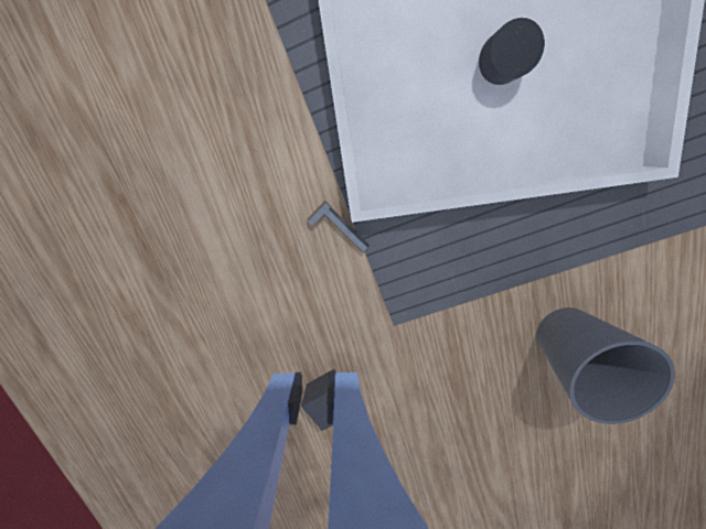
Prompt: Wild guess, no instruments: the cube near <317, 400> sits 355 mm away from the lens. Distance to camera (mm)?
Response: 325

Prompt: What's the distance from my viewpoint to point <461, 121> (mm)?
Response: 270

